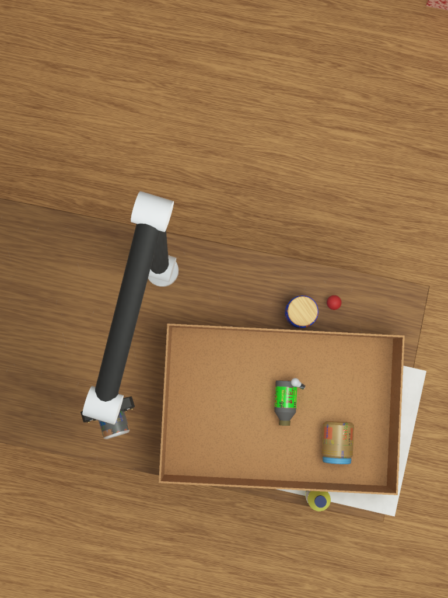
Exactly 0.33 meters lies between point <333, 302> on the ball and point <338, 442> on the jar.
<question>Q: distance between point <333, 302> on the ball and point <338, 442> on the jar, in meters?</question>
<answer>0.33 meters</answer>
